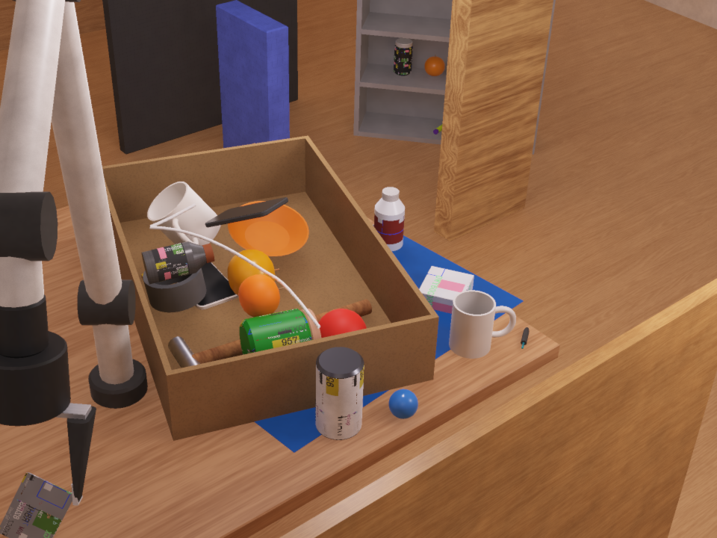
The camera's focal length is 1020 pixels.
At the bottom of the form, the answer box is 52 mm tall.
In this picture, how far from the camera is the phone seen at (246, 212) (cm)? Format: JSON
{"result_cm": 170.7}

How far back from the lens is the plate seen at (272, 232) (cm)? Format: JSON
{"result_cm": 180.7}

